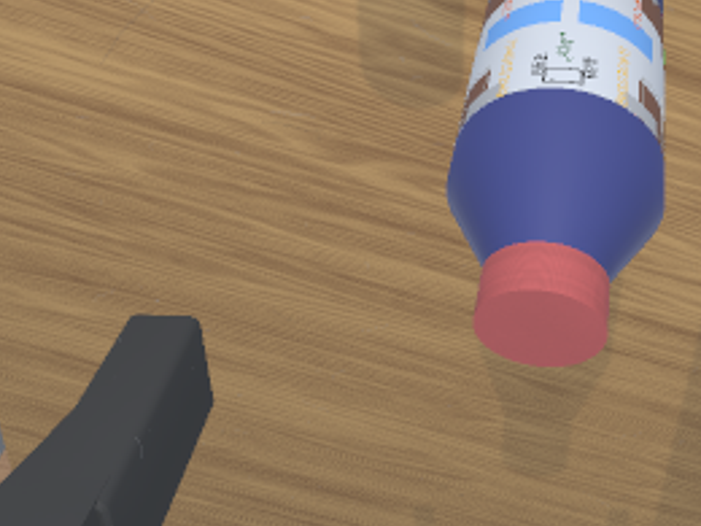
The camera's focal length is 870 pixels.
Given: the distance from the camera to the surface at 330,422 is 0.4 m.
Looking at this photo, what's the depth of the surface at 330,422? 0.4 m
